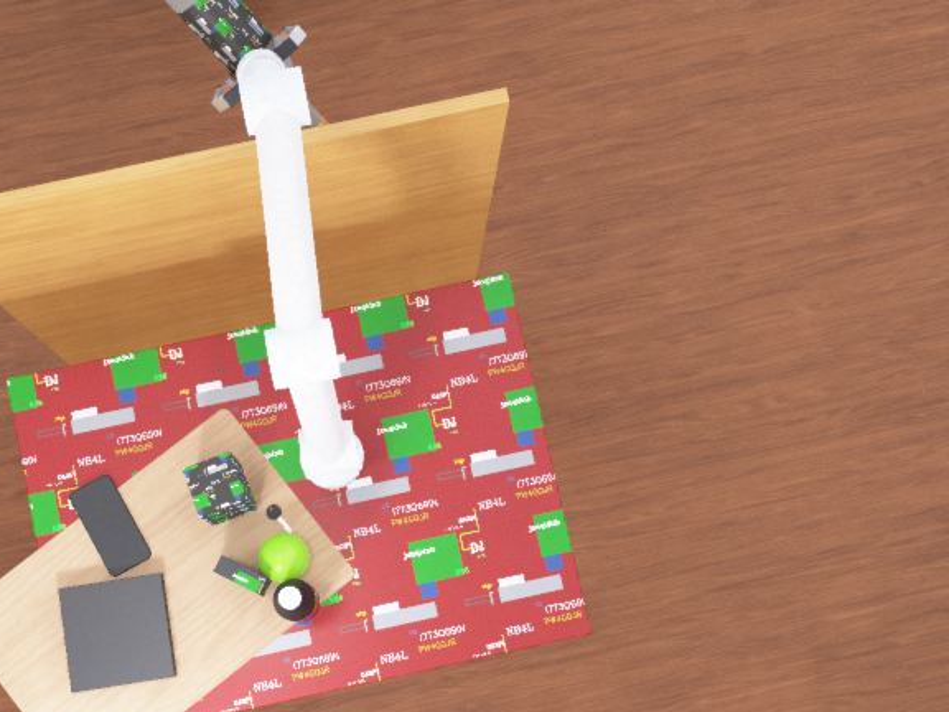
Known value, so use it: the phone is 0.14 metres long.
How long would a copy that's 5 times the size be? That comes to 0.7 metres.
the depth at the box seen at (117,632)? 2.49 metres from the camera.
